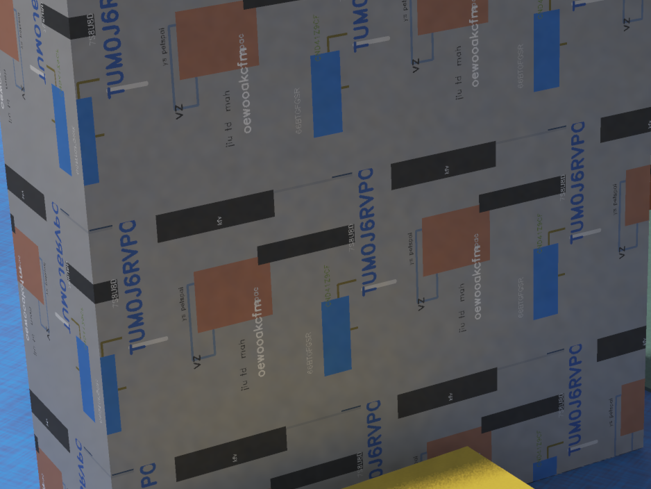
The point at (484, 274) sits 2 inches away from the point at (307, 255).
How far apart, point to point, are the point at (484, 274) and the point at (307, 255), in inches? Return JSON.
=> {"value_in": 2}
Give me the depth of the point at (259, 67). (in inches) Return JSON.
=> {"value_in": 16.4}
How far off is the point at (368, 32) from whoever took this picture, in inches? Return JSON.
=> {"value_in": 16.9}
